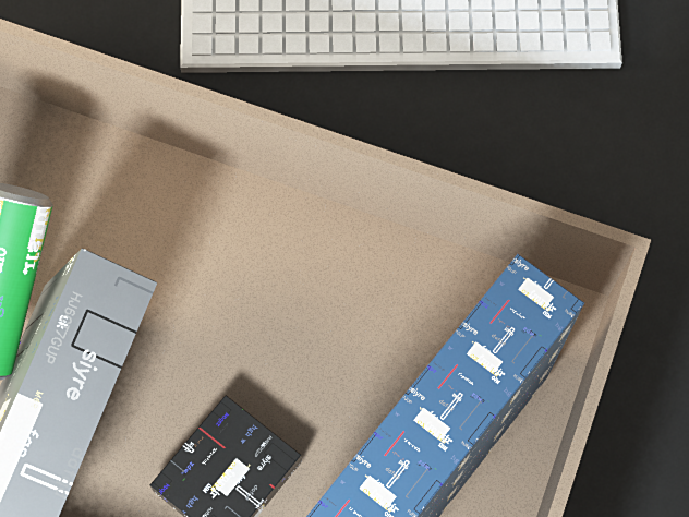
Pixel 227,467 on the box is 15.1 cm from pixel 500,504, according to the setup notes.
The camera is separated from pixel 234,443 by 87.6 cm.
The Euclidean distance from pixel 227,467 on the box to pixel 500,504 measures 15.1 cm.
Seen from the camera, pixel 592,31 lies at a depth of 97 cm.
